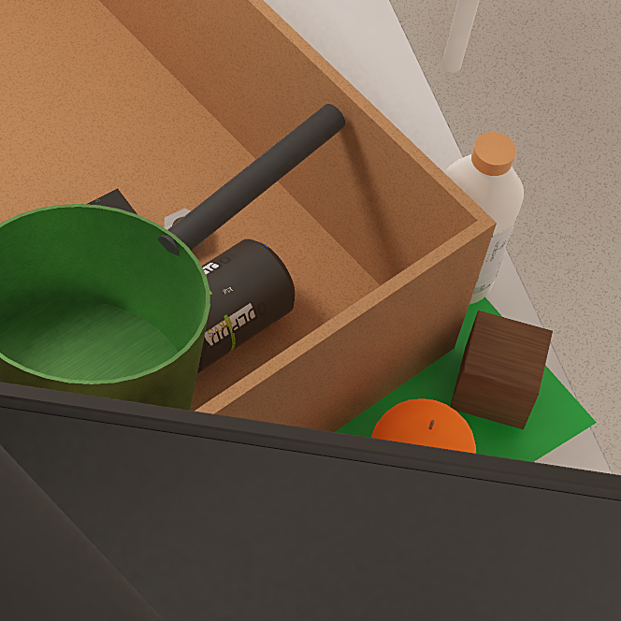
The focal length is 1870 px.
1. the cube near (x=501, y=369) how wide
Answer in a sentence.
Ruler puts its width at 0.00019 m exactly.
That 0.00019 m doesn't fit this picture. I'd estimate 0.06 m.
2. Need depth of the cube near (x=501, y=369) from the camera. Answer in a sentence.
It's 1.37 m away.
